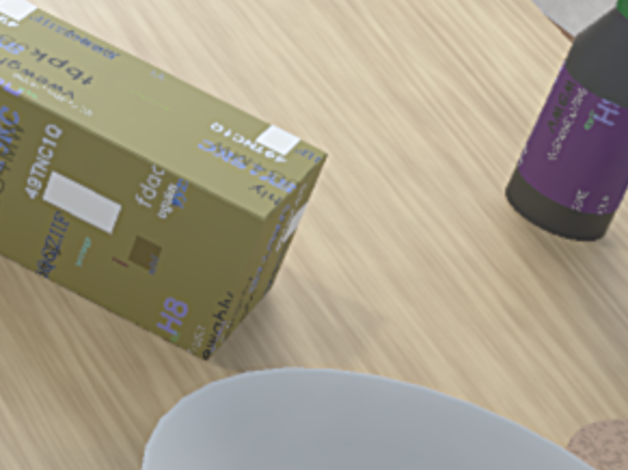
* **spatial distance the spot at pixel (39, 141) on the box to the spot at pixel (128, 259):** 5 cm
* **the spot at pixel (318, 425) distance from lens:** 96 cm
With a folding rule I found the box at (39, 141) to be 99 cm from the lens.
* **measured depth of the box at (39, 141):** 99 cm
